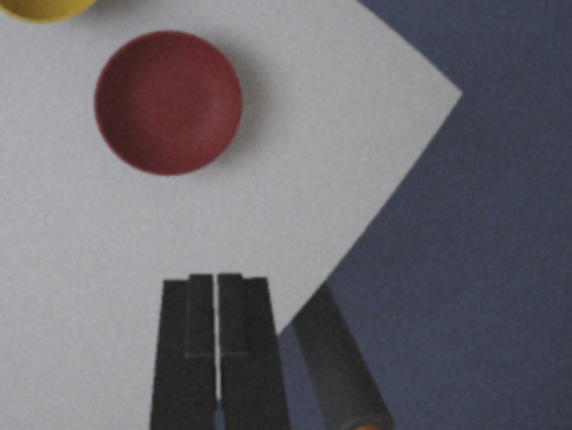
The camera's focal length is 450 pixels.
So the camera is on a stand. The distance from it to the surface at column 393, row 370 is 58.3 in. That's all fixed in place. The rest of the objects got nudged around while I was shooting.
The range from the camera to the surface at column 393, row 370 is 58.3 in.
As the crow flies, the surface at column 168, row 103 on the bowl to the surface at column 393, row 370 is 54.7 in.
